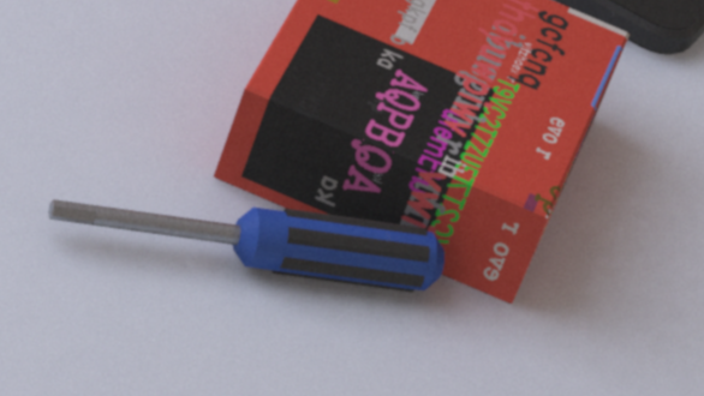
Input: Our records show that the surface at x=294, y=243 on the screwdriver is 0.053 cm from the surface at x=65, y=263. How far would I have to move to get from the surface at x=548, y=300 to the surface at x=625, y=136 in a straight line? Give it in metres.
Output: My estimate is 0.078 m.
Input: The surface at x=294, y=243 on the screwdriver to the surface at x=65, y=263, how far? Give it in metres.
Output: It looks closer to 0.053 m, so I'd double-check that 0.053 cm.
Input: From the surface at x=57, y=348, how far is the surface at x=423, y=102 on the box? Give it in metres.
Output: Just about 0.118 m.
